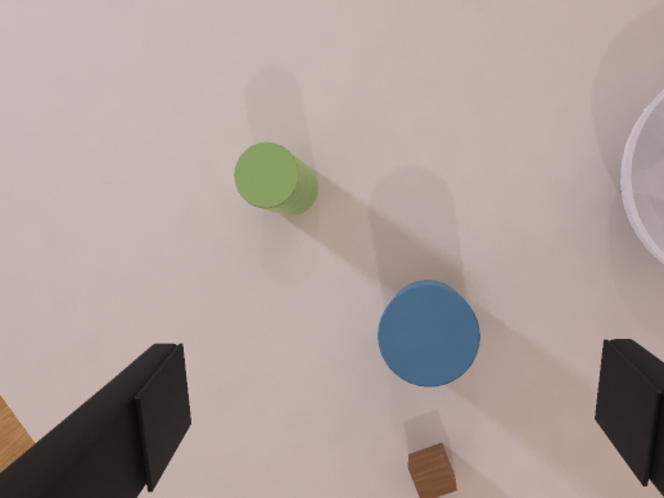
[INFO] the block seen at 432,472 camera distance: 11.9 inches
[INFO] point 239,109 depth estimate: 13.6 inches
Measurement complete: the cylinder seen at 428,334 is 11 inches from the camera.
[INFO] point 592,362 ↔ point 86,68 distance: 15 inches
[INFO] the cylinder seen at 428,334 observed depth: 11 inches
